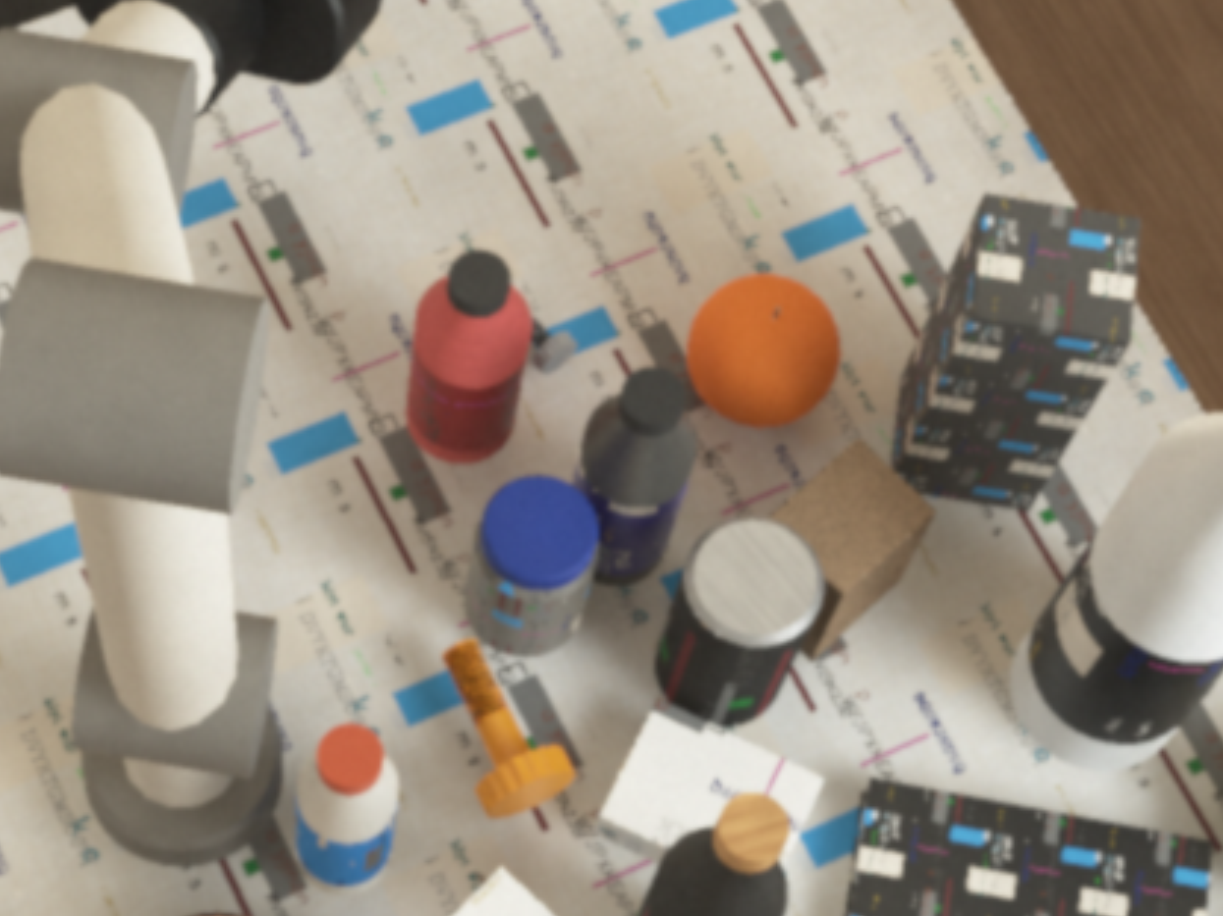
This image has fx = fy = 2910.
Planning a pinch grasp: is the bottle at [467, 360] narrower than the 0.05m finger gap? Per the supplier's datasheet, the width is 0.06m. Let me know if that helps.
No.

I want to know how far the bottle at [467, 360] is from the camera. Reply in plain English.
The camera is 1.6m from the bottle at [467, 360].

